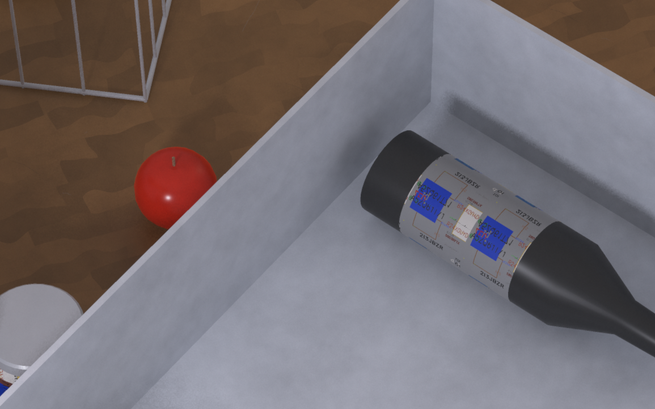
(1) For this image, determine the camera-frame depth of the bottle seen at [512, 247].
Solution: 2.34 metres.
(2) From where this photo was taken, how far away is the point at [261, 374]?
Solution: 2.35 metres.
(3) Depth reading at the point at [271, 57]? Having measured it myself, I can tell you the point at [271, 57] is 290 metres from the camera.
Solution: About 2.55 metres, going by the photo. Is 290 metres a typo?
